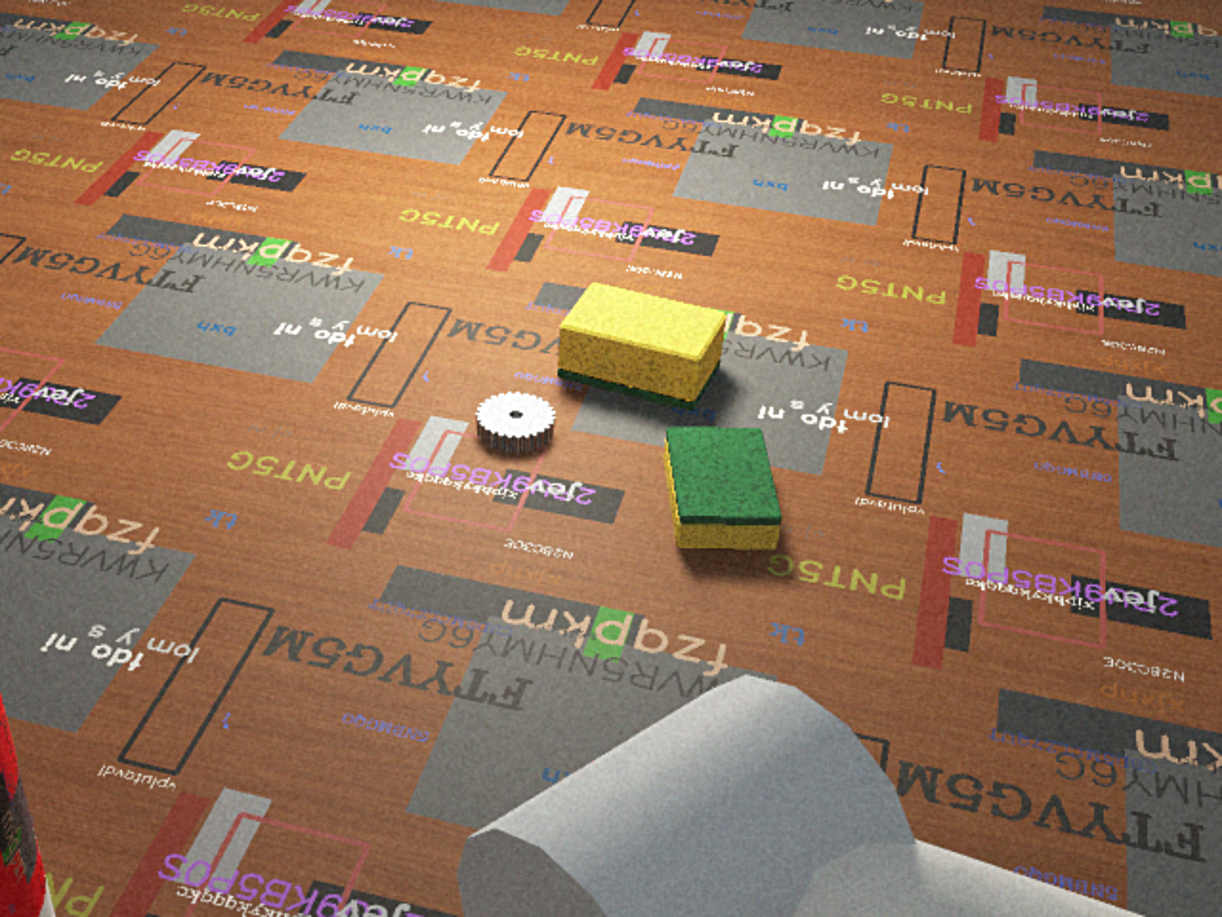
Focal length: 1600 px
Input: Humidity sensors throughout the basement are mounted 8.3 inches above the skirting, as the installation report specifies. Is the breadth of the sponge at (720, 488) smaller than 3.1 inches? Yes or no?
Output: yes
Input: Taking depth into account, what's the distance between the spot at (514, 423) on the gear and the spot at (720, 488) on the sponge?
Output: 5.5 inches
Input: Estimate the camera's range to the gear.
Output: 38.1 inches
